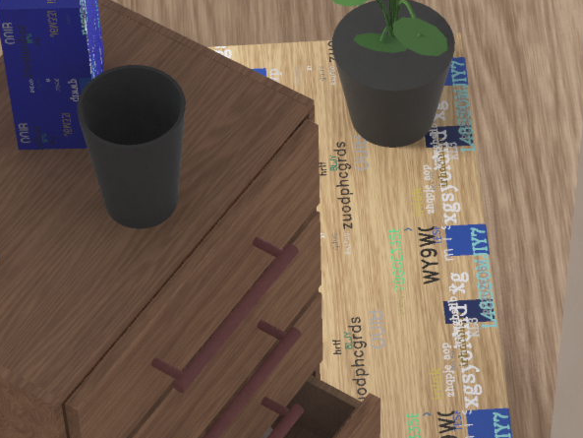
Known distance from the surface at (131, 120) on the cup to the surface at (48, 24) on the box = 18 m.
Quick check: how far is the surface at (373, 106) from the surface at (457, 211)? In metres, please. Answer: 0.14 m
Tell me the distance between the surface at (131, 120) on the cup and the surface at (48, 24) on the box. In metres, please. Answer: That 18 m doesn't fit this picture. I'd estimate 0.11 m.
